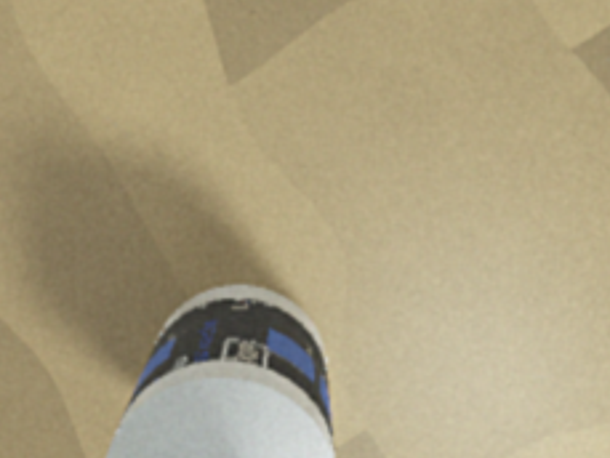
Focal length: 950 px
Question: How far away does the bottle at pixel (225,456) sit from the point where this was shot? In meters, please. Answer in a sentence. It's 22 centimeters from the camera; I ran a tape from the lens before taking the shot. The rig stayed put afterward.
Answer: It's 0.22 m, as stated.

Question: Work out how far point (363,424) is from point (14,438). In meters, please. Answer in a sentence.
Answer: It comes to 0.121 m.

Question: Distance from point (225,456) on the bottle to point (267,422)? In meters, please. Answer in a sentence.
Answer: It comes to 0.015 m.

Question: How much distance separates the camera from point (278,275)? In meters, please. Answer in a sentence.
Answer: The depth is 0.319 m.

